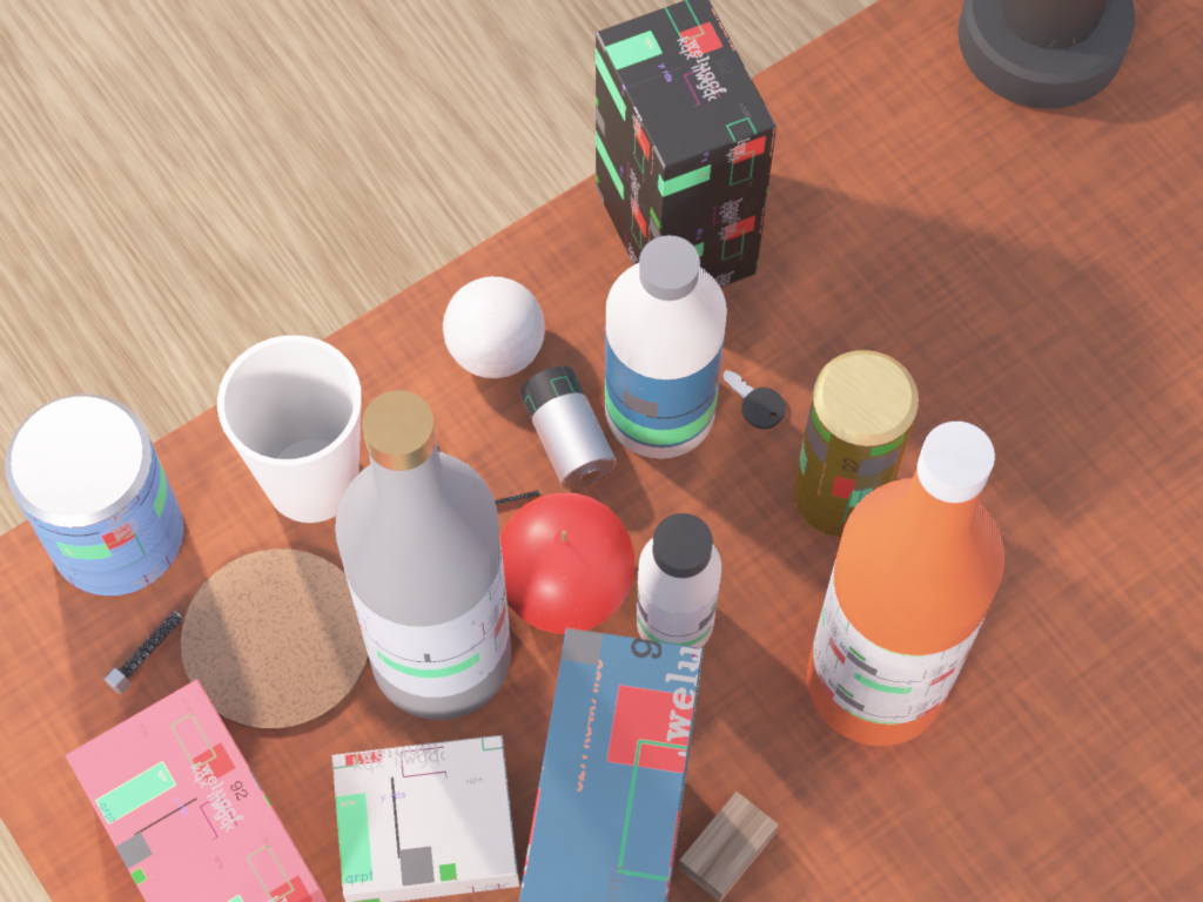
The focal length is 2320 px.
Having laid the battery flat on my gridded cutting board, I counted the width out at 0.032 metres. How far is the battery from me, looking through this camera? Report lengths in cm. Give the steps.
Actual span ≈ 3.2 cm, as given
Endpoints: (540, 439), (593, 415)
Span in the image = √((593 - 540)² + (439 - 415)²) = 58 px
Distance = focal length · actual span / span in the image = 2320 · 3.2 / 58 = 128.0 cm
